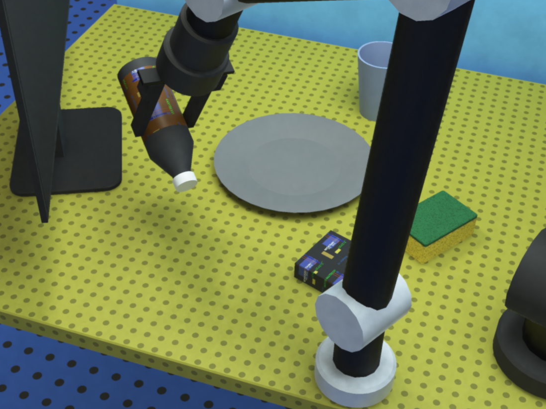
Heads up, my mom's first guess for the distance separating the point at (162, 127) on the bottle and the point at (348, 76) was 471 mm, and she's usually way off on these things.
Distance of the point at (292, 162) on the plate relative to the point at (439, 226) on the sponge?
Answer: 278 mm
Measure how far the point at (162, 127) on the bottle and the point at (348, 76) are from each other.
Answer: 567 mm
